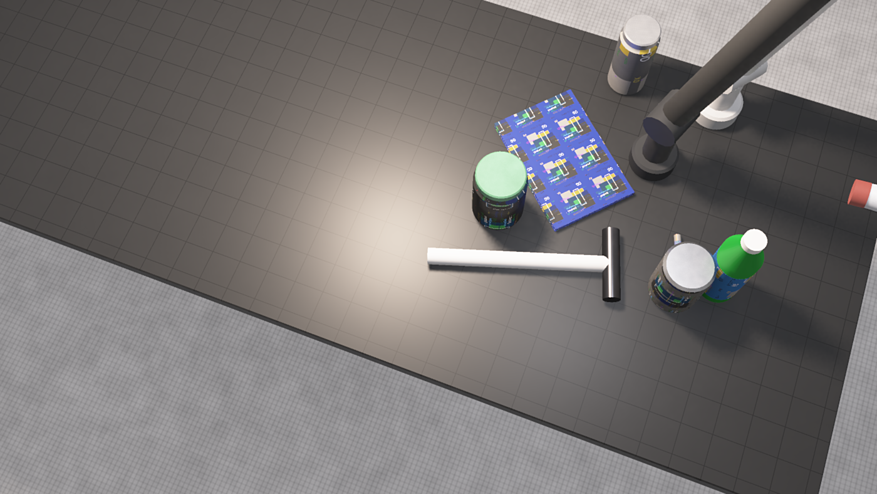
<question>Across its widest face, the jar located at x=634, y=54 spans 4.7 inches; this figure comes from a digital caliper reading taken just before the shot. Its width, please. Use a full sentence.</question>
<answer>The width across the jar located at x=634, y=54 works out to 4.7 inches.</answer>
